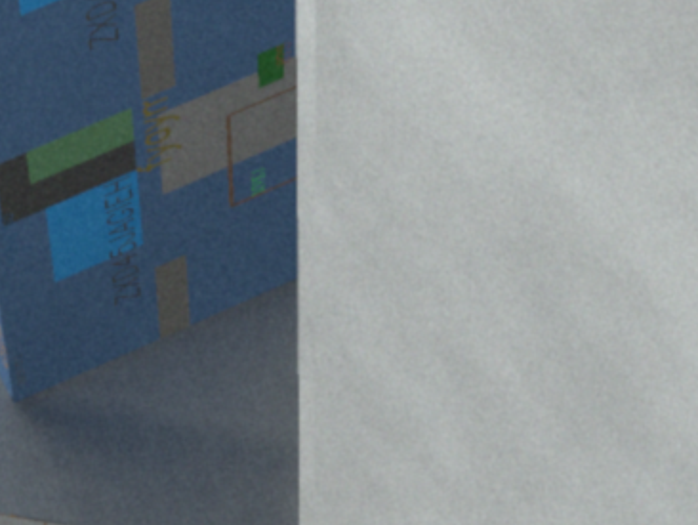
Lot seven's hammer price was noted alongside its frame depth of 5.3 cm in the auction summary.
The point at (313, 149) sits 54.3 cm from the camera.
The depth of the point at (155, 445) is 74.4 cm.
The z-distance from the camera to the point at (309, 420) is 62.4 cm.
